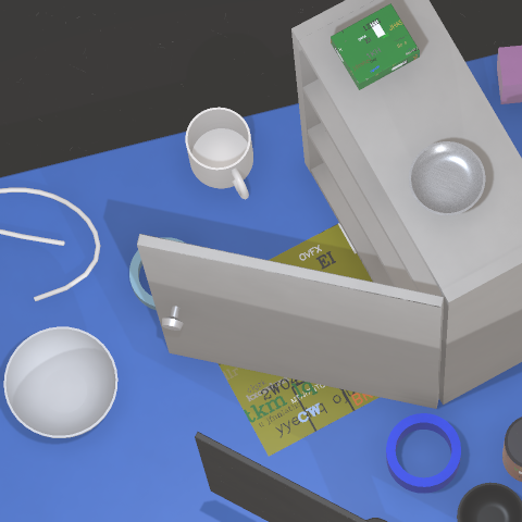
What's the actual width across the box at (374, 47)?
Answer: ~0.09 m
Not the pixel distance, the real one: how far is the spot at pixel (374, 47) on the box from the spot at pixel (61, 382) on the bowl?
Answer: ~0.81 m
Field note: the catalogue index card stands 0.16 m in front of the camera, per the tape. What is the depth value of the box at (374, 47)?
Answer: ~4.17 m
